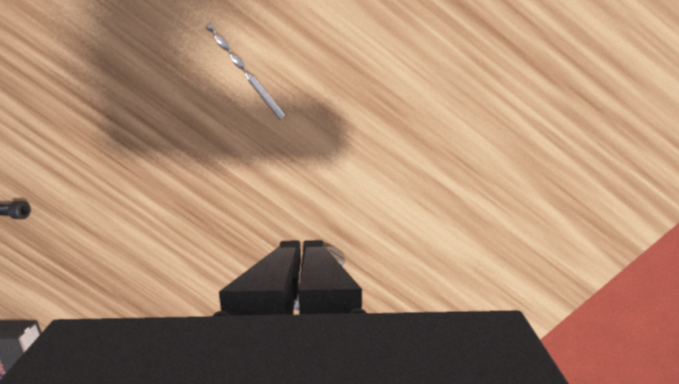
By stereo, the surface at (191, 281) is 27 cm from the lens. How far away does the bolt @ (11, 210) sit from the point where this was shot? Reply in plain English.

The distance between the lens and the bolt @ (11, 210) is 25.6 cm.

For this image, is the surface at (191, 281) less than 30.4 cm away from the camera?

yes

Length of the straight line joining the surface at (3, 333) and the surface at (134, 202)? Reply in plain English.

Straight-line distance, the surface at (3, 333) to the surface at (134, 202): 12.6 cm.

